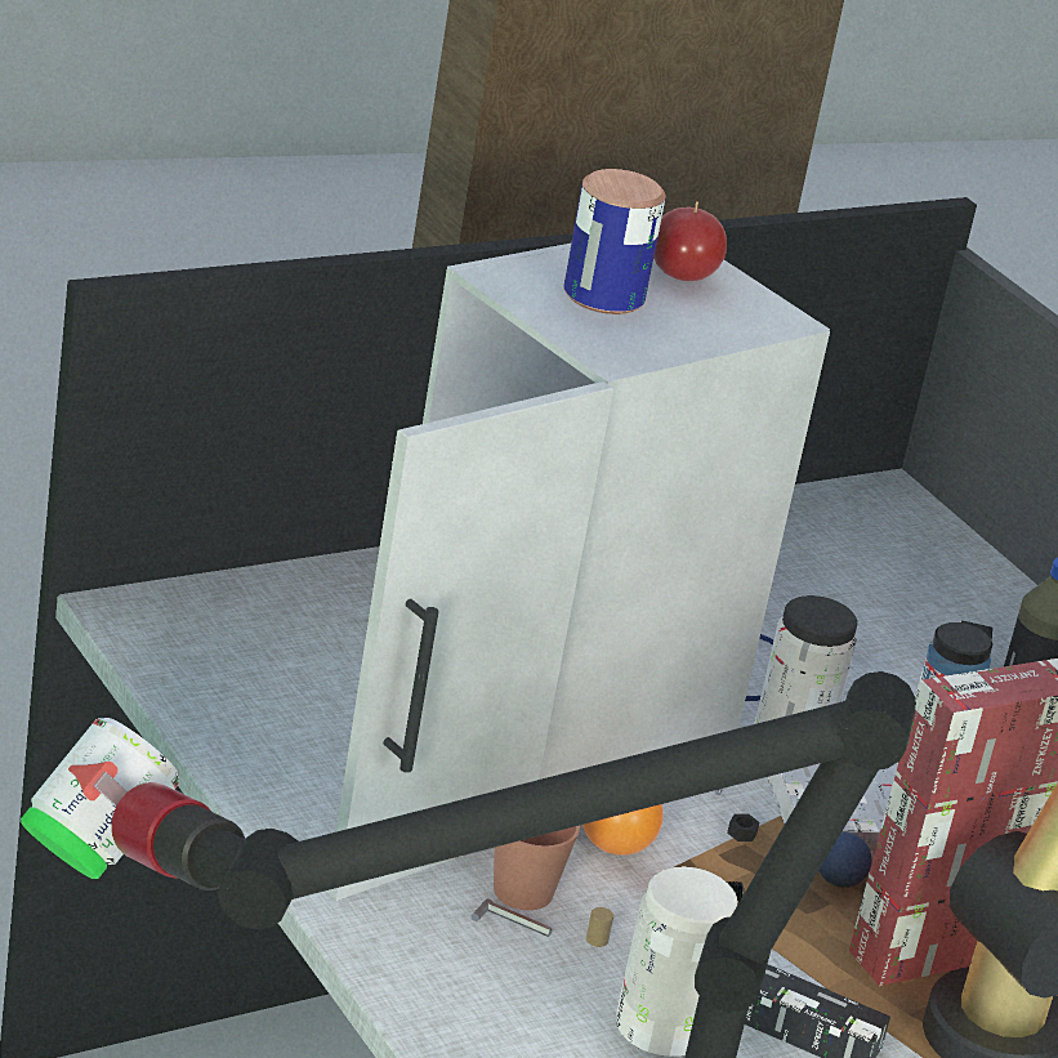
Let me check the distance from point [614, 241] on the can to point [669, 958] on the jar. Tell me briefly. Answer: Between point [614, 241] on the can and point [669, 958] on the jar, the distance is 63 cm.
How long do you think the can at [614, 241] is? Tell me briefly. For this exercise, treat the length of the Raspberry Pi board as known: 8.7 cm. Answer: The true length of the can at [614, 241], not its pixel size, is 13 cm.
